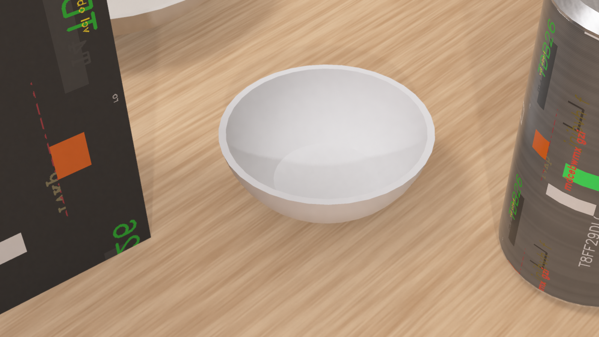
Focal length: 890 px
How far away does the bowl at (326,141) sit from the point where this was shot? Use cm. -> 39.9 cm
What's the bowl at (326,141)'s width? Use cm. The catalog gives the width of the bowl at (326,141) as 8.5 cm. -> 8.5 cm
